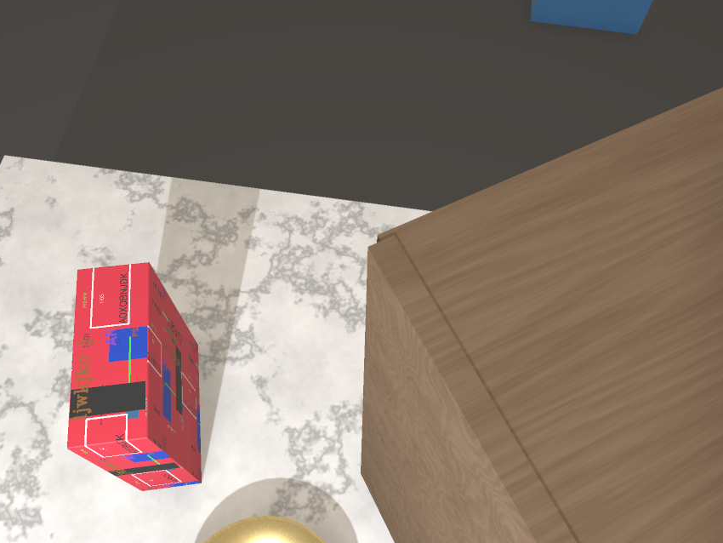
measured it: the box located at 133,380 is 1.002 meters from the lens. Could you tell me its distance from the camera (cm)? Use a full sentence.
Seen from the camera, the box located at 133,380 lies at a depth of 100.2 cm.
